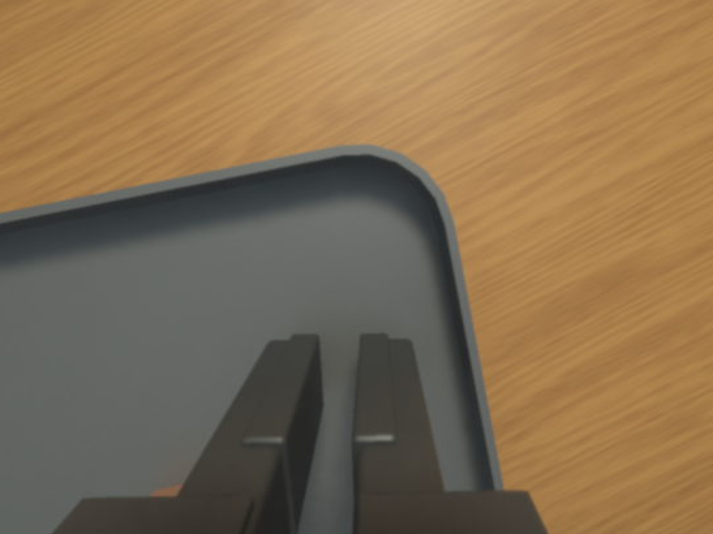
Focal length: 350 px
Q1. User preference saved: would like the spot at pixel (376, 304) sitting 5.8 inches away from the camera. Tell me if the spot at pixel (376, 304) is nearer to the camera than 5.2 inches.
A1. yes

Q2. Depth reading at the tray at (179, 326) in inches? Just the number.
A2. 4.3

